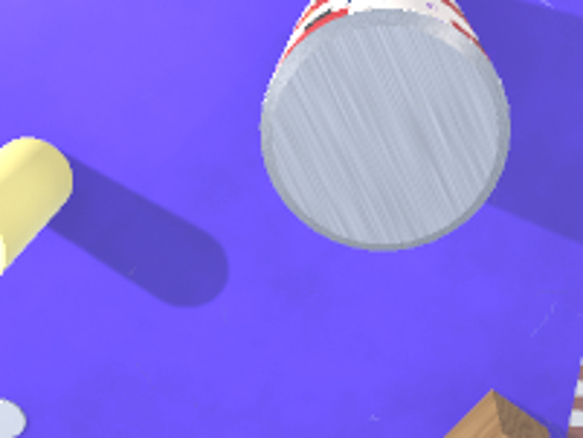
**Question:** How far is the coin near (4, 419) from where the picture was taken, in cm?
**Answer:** 44.2

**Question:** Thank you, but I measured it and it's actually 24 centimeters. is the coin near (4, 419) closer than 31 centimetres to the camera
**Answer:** Yes.

